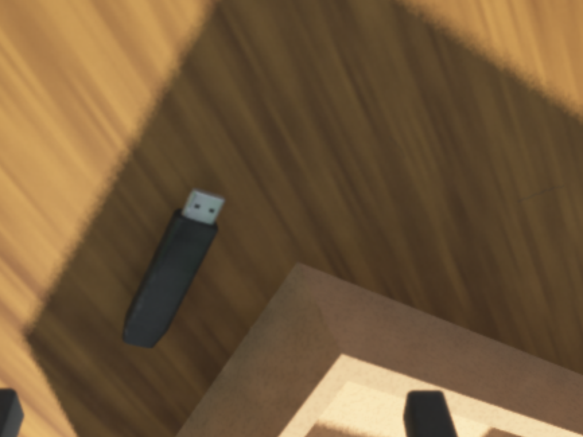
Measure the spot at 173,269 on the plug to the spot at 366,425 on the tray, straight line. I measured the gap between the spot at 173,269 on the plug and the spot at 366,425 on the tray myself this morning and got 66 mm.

66 mm.

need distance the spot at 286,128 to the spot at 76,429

About 75 mm.

